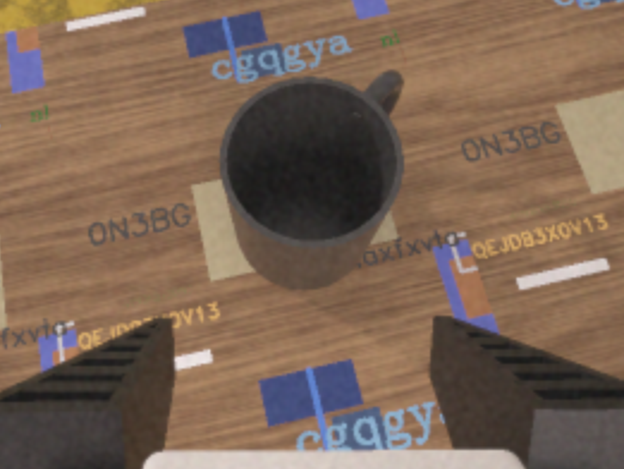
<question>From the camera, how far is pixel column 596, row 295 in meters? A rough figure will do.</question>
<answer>roughly 0.35 m</answer>
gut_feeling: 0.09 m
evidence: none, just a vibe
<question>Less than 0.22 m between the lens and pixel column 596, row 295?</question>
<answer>nope</answer>
